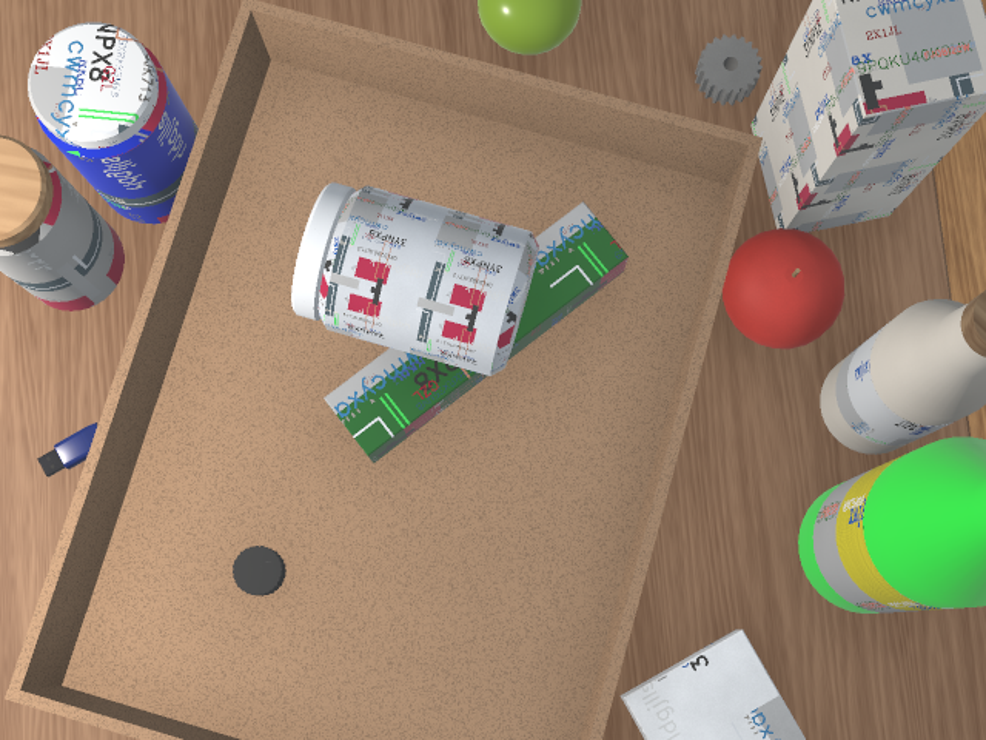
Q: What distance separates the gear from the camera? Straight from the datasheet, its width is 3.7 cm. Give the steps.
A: True size ≈ 3.7 cm (your figure)
Opposite edges: (698, 60), (757, 79)
Size in pixels = sqrt((757 - 698)^2 + (79 - 60)^2) = 62 px
Focal length ≈ 1450 px
Depth = focal length * true size / size in pixels = 1450 * 3.7 / 62 = 86.5 cm
